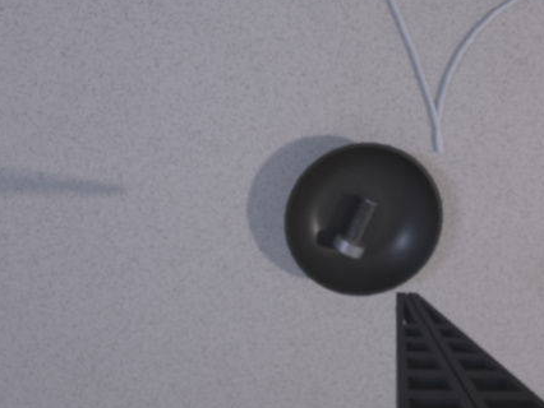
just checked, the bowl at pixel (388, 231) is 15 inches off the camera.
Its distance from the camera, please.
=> It's 15 inches away.
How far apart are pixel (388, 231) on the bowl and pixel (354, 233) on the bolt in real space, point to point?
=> It comes to 1.9 inches.
